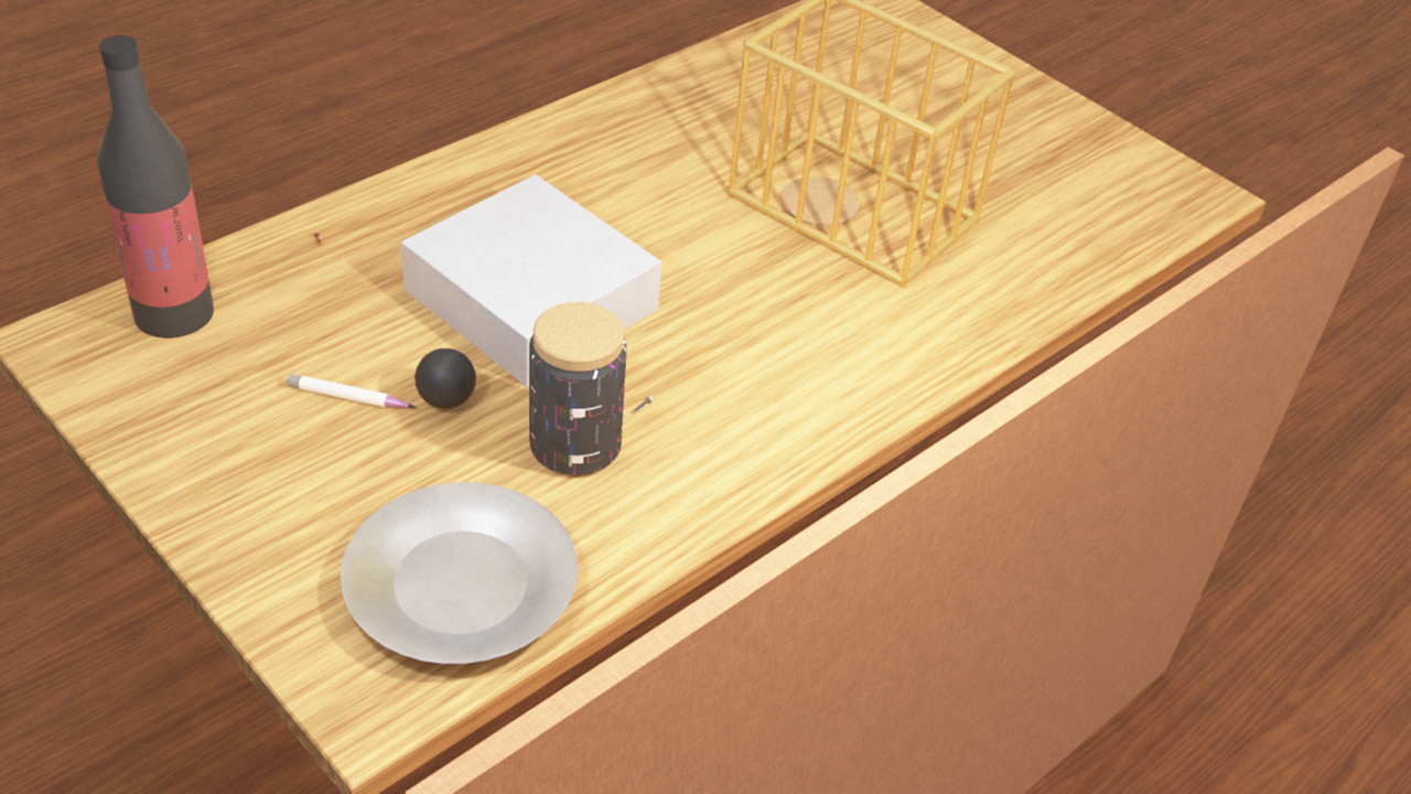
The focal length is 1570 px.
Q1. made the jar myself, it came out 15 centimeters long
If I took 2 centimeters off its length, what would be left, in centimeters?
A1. 13 centimeters

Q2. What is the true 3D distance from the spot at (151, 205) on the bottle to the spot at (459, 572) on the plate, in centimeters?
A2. 42 centimeters

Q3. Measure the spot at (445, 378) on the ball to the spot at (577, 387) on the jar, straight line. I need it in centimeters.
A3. 15 centimeters

